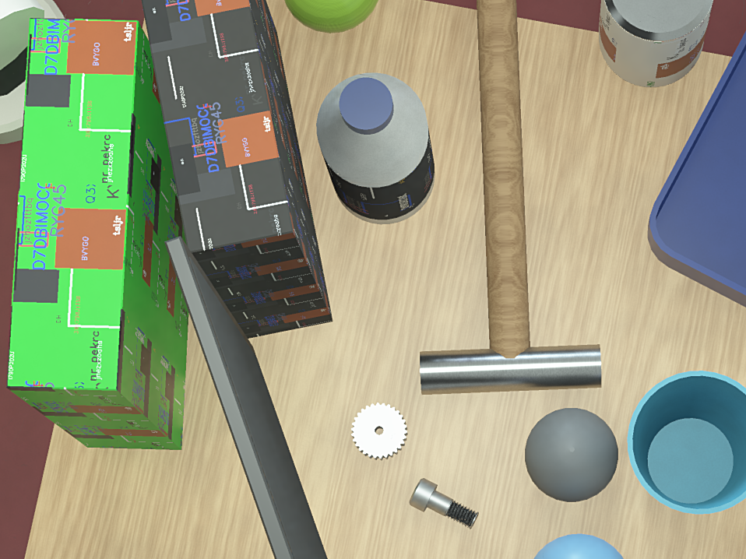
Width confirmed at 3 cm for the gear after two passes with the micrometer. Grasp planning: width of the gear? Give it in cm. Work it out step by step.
Actual size ≈ 3.0 cm (given)
No estimate is needed, so the answer is 3.0 cm.
